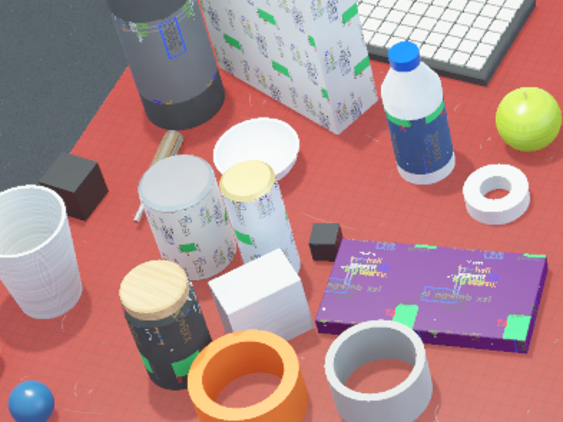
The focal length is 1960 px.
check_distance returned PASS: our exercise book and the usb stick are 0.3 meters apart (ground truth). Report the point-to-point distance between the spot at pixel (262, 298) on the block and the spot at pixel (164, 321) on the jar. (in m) It comes to 0.1 meters.
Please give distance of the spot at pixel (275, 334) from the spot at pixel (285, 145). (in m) Just about 0.25 meters.
